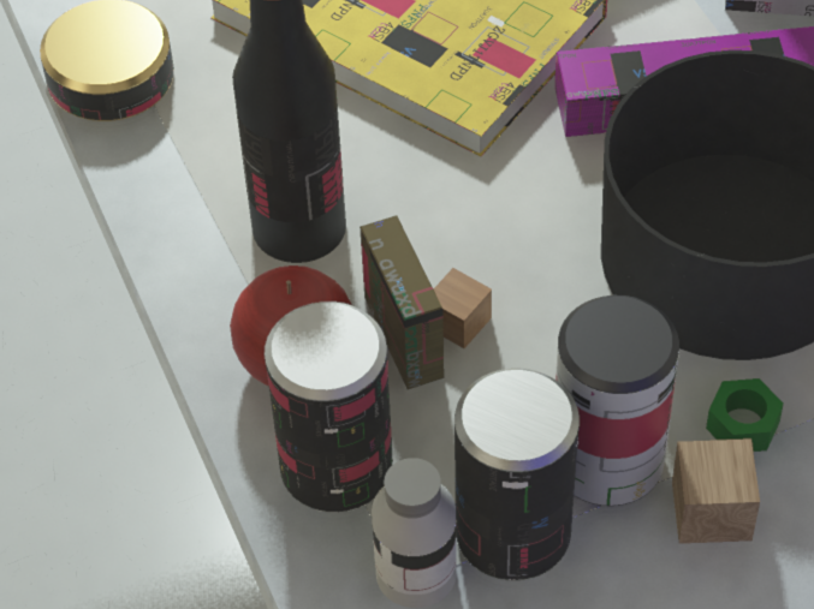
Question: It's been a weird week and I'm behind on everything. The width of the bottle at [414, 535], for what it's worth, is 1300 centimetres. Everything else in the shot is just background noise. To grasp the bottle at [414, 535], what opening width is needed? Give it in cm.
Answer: It looks closer to 4.4 centimetres, so I'd double-check that 1300 centimetres.

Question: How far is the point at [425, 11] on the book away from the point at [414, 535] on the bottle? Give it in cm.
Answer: Around 44.6 centimetres

